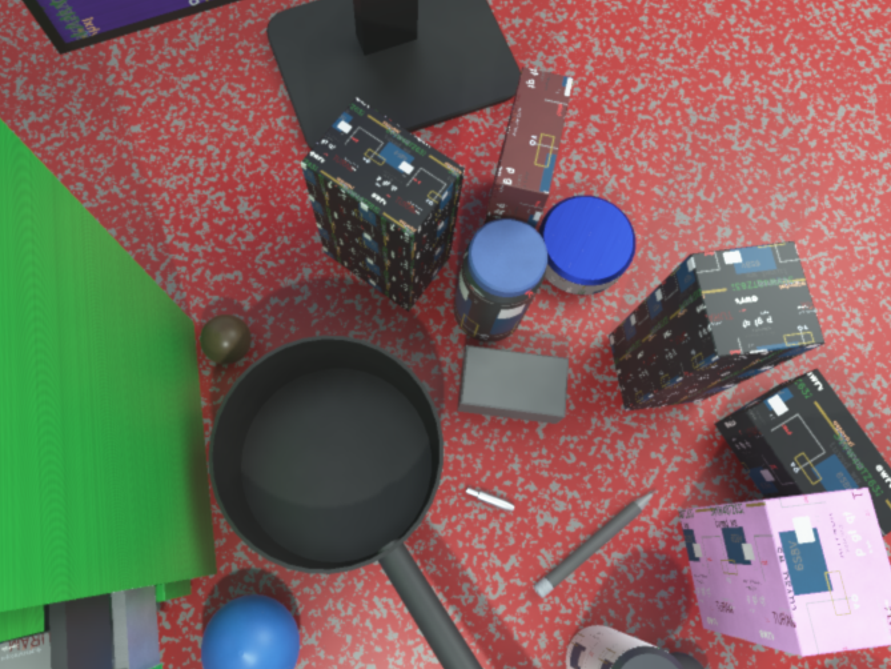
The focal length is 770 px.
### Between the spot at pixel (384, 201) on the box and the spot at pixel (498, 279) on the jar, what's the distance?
99mm

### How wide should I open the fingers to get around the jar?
57mm

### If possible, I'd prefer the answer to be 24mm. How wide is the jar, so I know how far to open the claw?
57mm

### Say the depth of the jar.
549mm

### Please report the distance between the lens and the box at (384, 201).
527mm

